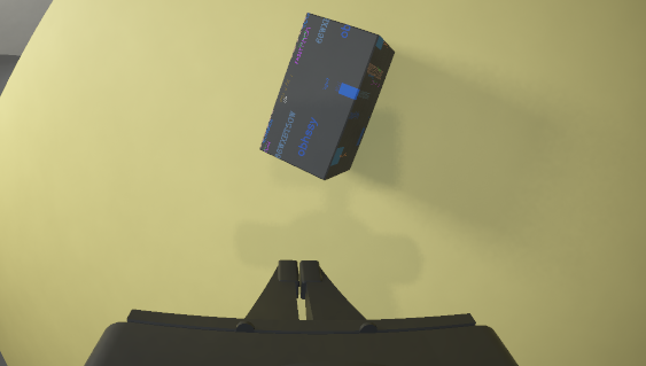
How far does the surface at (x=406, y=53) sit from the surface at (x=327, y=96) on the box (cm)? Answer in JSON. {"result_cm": 7}
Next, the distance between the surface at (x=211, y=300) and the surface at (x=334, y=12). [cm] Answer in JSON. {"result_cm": 24.5}
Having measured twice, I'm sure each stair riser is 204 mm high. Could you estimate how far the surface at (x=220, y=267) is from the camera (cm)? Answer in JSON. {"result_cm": 30.5}
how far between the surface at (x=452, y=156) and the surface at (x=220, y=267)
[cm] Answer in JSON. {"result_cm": 19.5}
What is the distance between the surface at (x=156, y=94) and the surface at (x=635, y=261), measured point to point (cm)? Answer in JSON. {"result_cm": 38.1}
